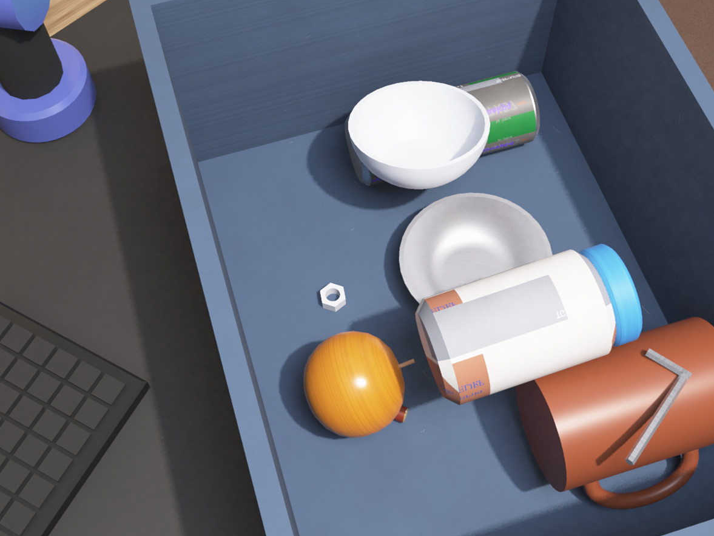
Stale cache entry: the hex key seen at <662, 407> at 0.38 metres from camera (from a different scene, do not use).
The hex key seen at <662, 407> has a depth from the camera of 0.522 metres.
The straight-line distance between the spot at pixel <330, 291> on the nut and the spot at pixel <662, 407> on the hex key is 0.242 metres.
